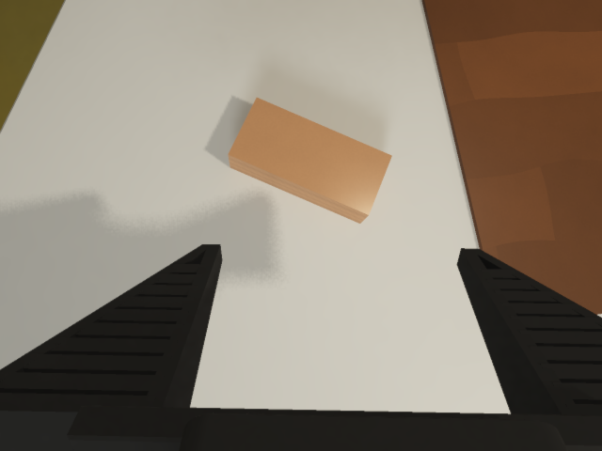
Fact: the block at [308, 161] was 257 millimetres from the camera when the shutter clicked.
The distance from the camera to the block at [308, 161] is 257 millimetres.
